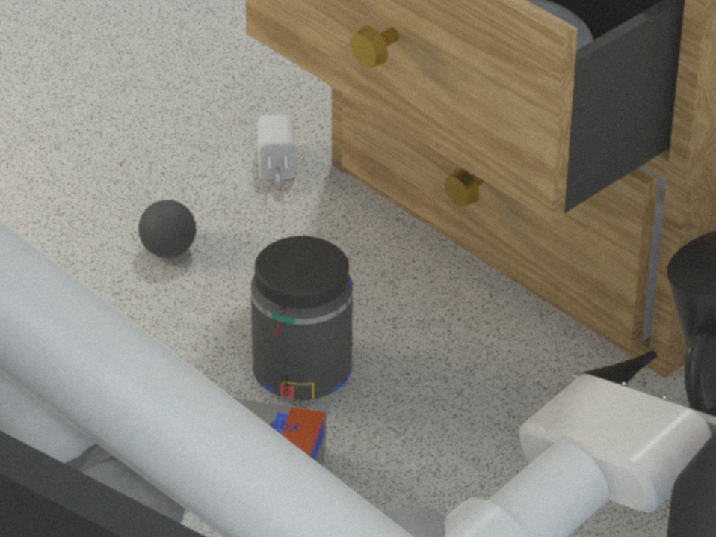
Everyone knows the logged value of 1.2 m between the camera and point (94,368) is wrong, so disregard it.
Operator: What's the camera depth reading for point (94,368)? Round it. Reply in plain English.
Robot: About 1.4 m.
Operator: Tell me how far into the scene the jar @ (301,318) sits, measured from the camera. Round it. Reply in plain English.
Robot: Around 1.8 m.
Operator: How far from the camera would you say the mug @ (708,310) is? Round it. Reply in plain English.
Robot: 1.7 m.
